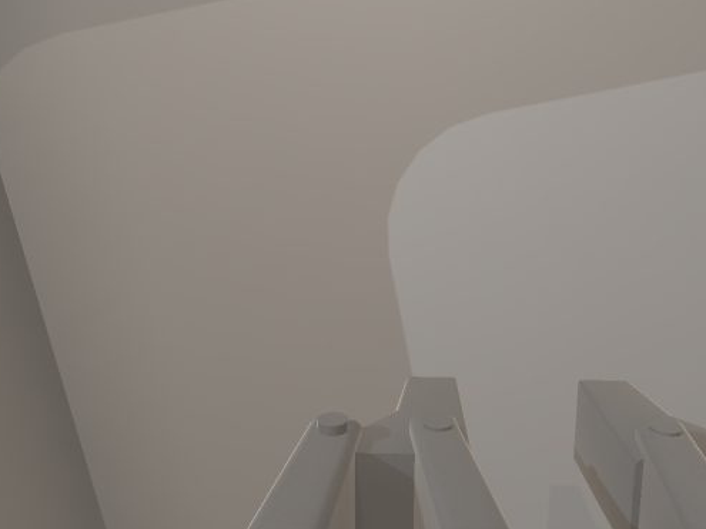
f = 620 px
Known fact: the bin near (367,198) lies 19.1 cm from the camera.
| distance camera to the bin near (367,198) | 19.1 cm. |
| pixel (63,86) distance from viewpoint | 18.9 cm. |
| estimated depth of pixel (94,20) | 18.5 cm. |
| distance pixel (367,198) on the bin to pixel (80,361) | 10.7 cm. |
